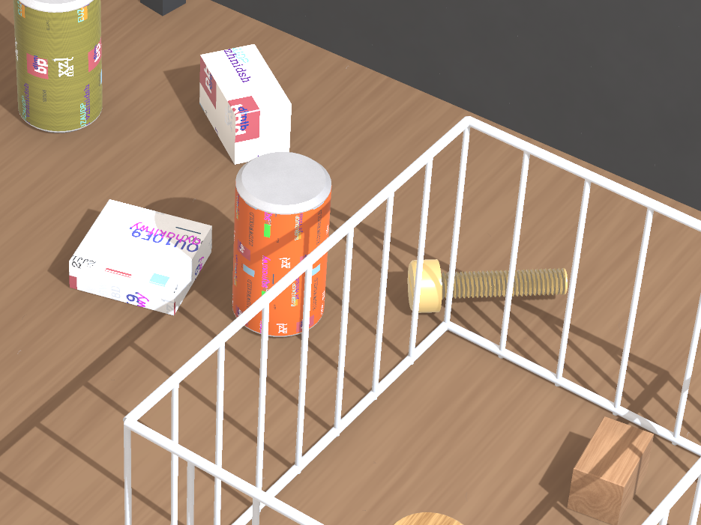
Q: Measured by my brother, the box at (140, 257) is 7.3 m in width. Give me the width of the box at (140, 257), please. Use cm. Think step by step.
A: 7.3 m can't be right, so I'll go by the picture.
Depth ~ 182.8 cm
Edges: (82, 241), (199, 272)
Span in the image = sqrt((199 - 82)**2 + (272 - 241)**2) = 121 px
Focal length ~ 2530 px
True span = depth * span in the image / focal length = 182.8 * 121 / 2530 = 8.7 cm
